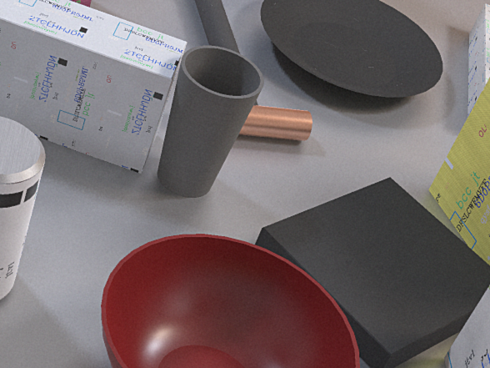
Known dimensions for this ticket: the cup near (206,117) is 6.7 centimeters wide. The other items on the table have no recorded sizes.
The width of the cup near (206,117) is 6.7 centimeters.
